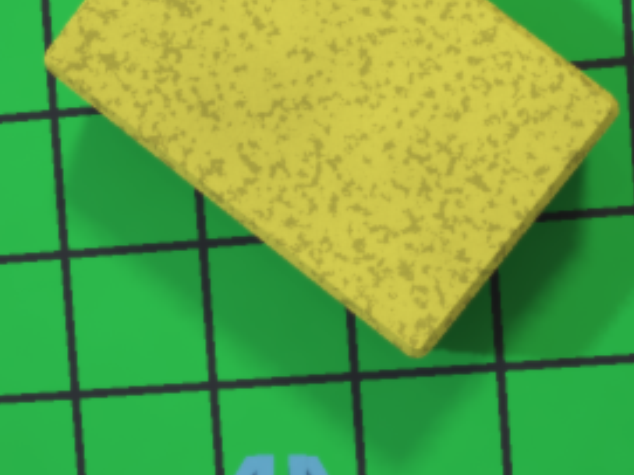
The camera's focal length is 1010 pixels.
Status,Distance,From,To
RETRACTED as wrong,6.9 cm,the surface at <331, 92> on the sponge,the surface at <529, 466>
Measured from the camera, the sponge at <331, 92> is 21.3 cm away.
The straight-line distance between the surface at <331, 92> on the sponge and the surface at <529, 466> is 10.3 cm.
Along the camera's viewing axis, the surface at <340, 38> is 21.4 cm out.
